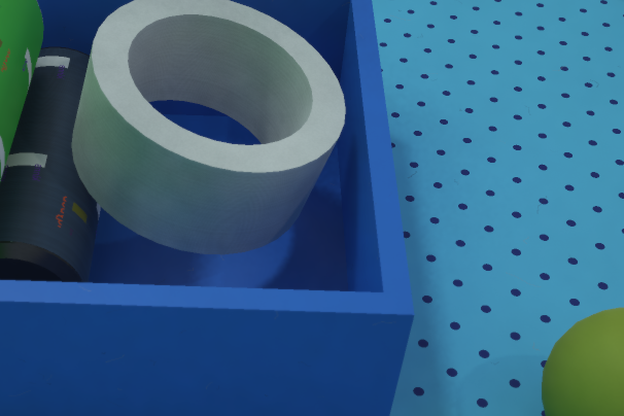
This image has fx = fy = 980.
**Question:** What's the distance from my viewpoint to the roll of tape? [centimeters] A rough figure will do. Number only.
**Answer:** 35

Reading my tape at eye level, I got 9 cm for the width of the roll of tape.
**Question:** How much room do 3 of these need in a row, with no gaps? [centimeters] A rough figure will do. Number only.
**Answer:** 27

